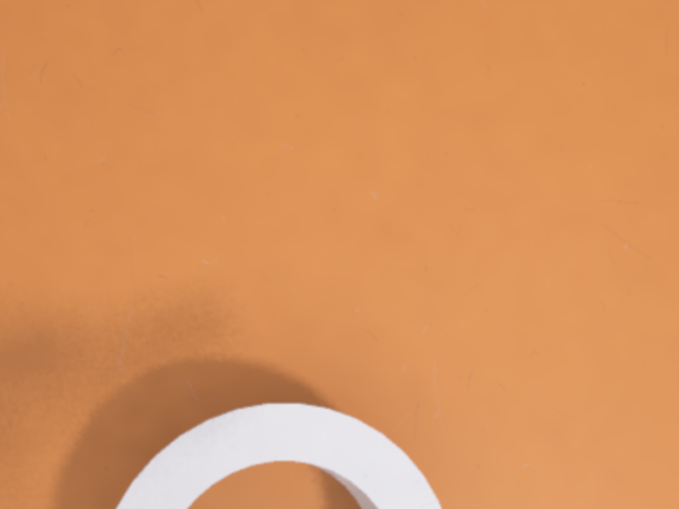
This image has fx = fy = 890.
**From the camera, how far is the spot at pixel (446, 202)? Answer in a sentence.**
The spot at pixel (446, 202) is at a depth of 360 millimeters.

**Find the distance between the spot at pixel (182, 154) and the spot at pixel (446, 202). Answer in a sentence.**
Measured point to point, the spot at pixel (182, 154) and the spot at pixel (446, 202) are 105 millimeters apart.

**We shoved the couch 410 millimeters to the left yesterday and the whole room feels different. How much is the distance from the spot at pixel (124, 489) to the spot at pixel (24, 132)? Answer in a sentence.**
The spot at pixel (124, 489) and the spot at pixel (24, 132) are 137 millimeters apart.

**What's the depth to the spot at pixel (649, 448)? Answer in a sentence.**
Seen from the camera, the spot at pixel (649, 448) lies at a depth of 351 millimeters.

